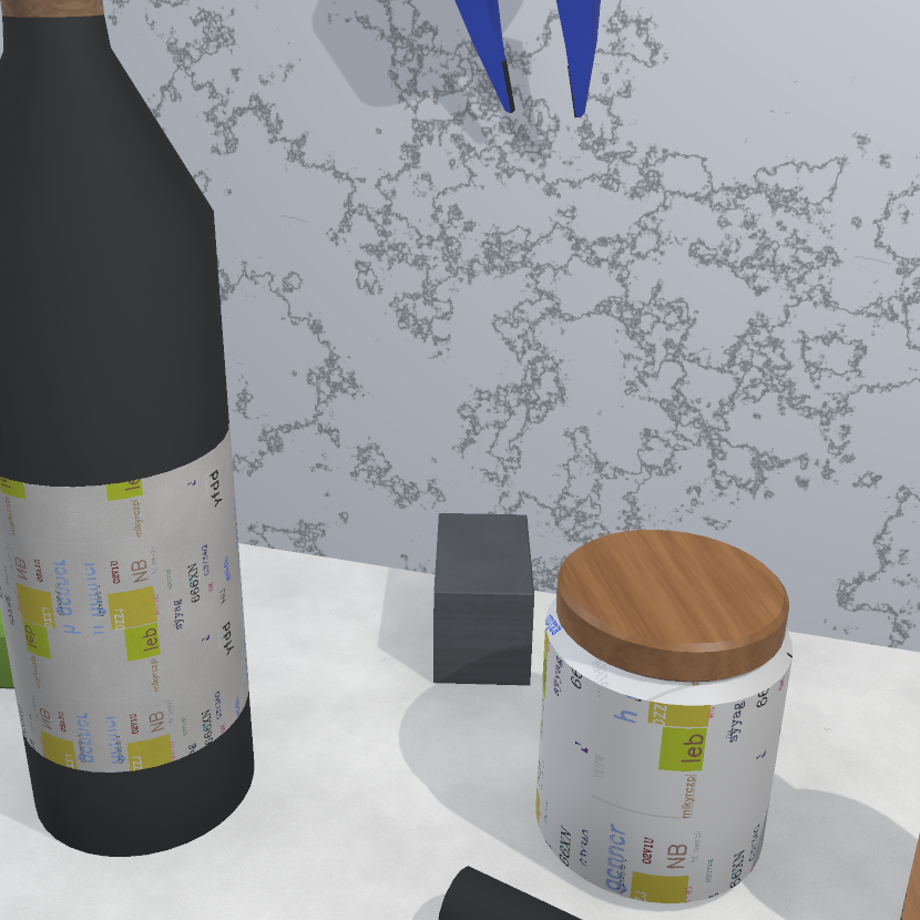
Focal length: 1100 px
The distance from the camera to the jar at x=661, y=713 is 14 in.
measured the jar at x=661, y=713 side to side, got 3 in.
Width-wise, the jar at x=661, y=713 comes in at 3 in.
